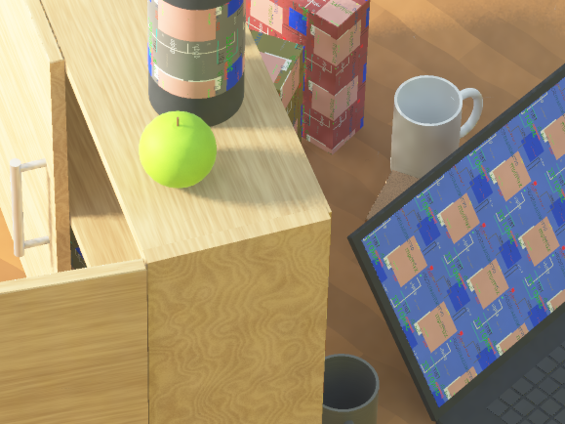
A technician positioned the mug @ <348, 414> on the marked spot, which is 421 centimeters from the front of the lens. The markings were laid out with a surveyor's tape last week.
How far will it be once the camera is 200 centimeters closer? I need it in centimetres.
221 centimeters
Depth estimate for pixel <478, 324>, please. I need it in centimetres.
435 centimeters
